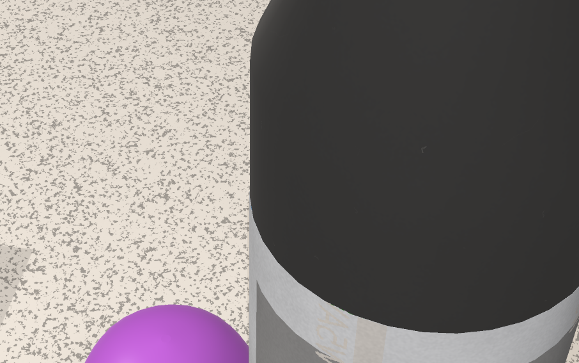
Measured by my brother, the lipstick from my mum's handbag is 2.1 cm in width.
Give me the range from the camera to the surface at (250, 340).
25.4 cm.
